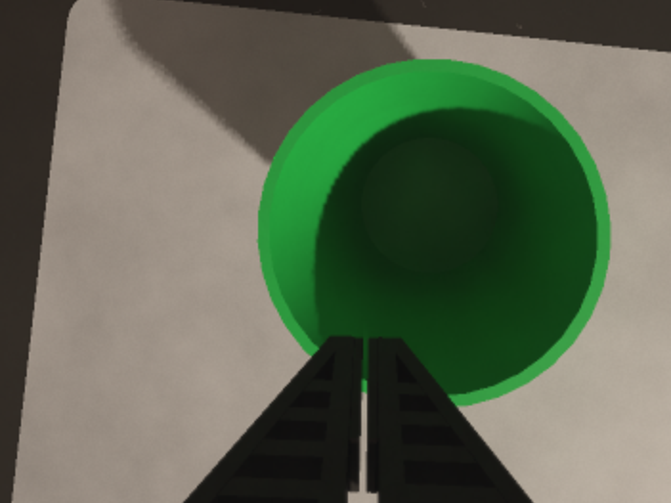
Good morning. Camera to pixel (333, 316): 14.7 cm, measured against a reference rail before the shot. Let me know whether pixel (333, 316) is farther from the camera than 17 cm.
No.
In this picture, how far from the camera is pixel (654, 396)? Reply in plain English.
Depth: 20.4 cm.
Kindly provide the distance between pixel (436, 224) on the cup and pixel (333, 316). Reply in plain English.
It comes to 6.9 cm.
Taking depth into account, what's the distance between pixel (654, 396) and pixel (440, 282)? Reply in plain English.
I get 7.7 cm.
